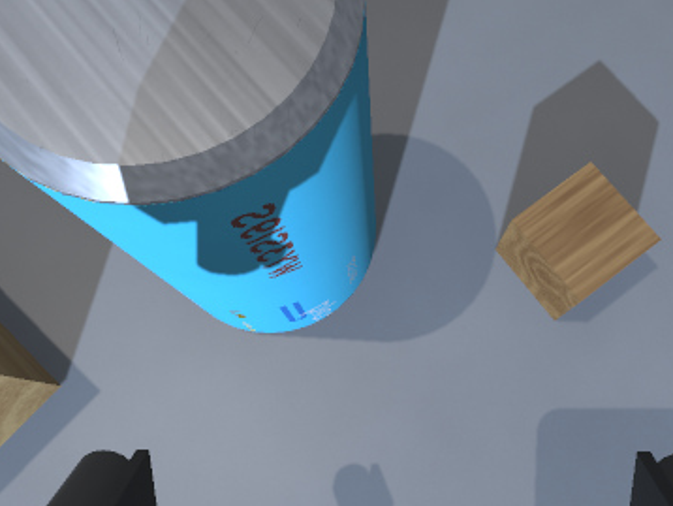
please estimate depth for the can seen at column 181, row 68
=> About 3.8 inches.
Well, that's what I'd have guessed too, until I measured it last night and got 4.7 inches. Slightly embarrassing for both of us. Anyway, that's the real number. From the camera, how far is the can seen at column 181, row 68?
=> 4.7 inches.
